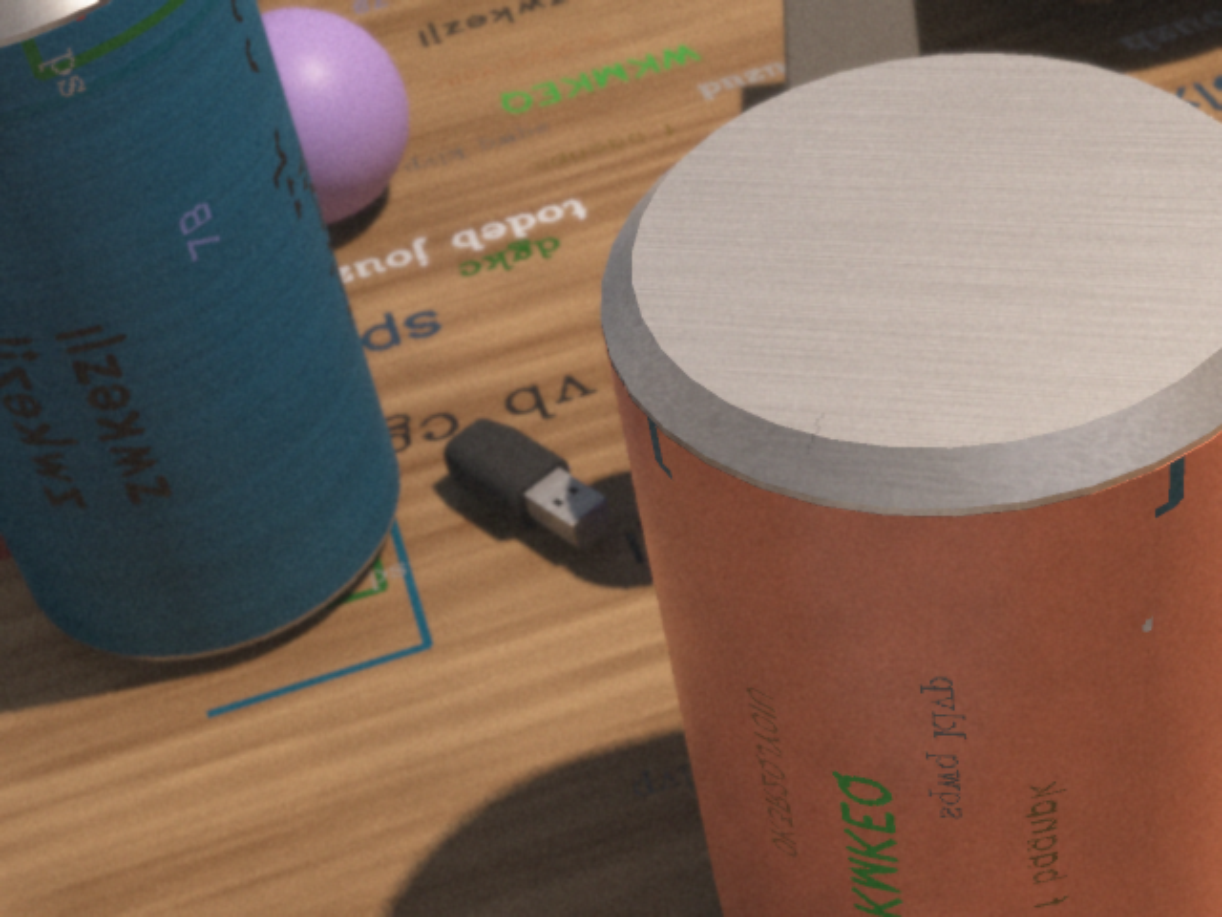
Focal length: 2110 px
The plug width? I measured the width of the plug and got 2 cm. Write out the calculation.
Actual size = 2.0 cm (from the question)
There's nothing to calculate: the width is 2.0 cm.
